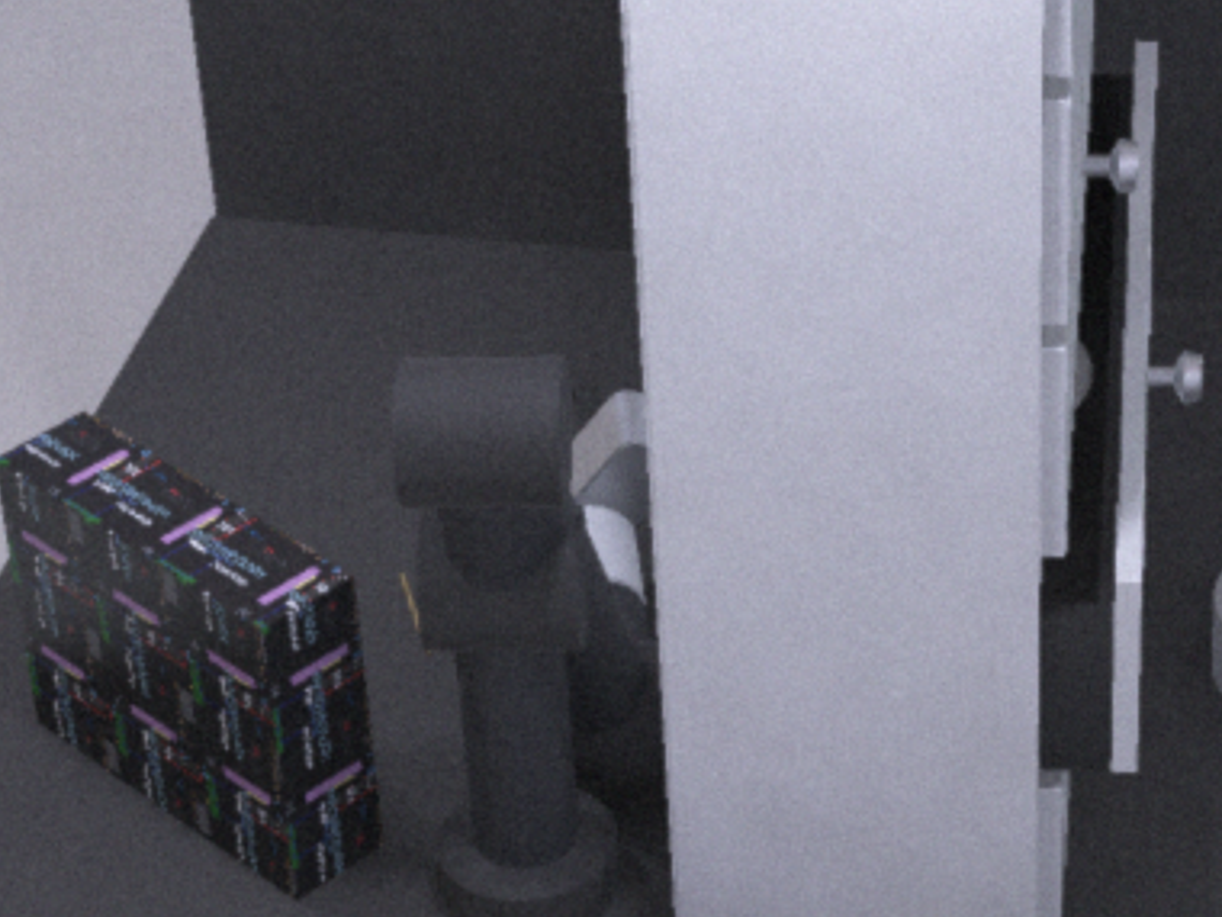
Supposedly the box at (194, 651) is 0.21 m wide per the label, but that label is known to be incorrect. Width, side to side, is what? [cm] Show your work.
Distance from the camera ≈ 210.0 cm
Edge pixels: (4, 518), (375, 773)
Size in pixels = √((375 − 4)² + (773 − 518)²) = 450 px
Focal length ≈ 4080 px
Actual size = distance from the camera × size in pixels / focal length = 210.0 × 450 / 4080 = 23.2 cm
